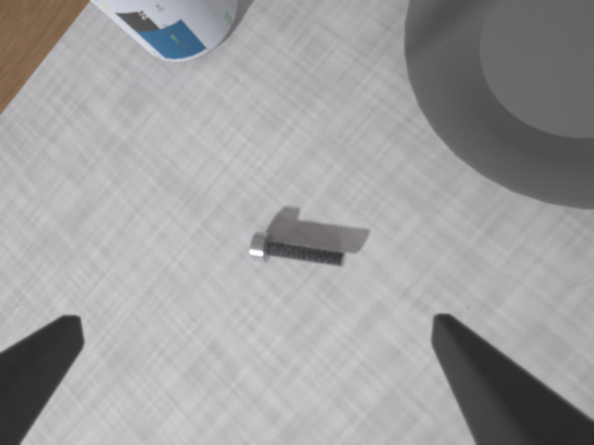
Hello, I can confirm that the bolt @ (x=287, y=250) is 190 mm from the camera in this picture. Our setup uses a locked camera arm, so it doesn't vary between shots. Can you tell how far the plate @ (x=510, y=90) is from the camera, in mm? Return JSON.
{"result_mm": 182}

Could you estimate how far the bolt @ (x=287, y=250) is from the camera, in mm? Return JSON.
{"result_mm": 190}

